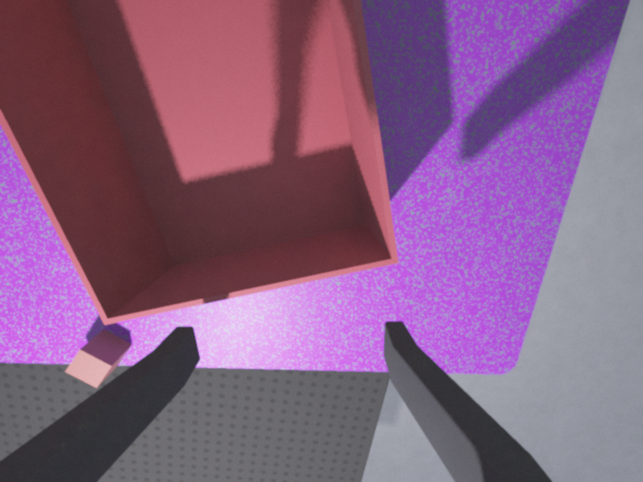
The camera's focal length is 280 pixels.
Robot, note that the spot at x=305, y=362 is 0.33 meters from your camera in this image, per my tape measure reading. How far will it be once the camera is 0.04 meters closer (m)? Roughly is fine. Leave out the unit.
0.29
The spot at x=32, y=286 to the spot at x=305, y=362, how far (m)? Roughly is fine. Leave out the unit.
0.3
